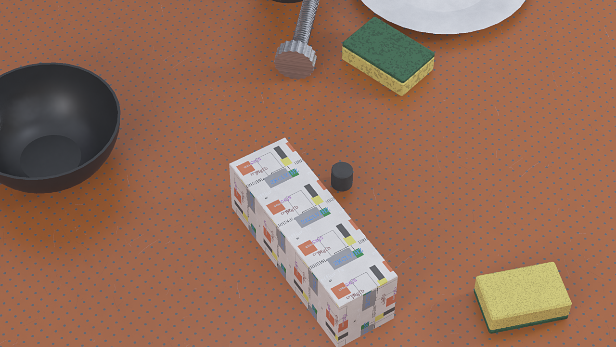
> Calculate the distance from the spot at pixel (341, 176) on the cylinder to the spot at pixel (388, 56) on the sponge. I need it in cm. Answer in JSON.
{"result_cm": 19}
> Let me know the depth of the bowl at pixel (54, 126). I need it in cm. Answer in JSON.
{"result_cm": 154}
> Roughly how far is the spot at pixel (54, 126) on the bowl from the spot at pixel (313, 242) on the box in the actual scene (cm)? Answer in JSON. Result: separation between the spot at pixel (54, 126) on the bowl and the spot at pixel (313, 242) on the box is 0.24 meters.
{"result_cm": 24}
